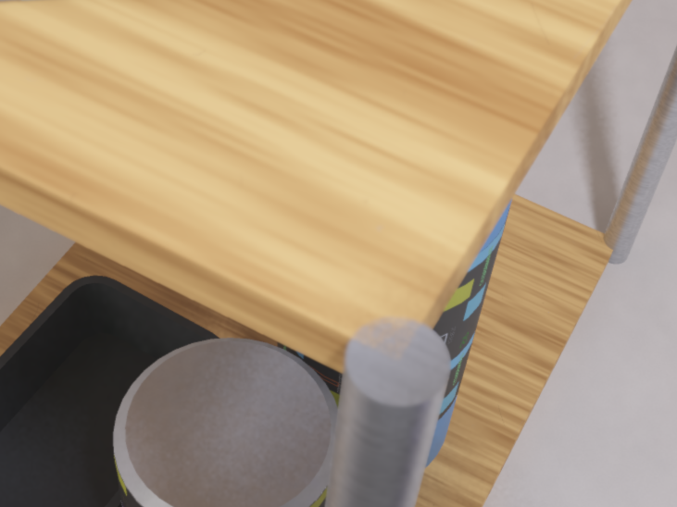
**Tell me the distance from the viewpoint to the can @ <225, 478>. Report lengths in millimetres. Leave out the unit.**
389

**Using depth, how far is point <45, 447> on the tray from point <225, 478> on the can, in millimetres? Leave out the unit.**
148

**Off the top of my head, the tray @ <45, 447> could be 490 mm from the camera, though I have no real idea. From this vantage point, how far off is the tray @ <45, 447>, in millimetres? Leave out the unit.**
510

